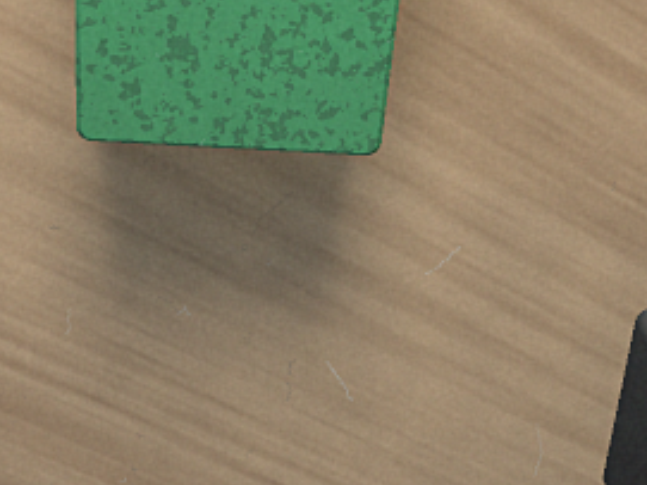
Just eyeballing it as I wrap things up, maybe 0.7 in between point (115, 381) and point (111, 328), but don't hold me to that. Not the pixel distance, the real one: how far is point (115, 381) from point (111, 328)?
approximately 0.6 in
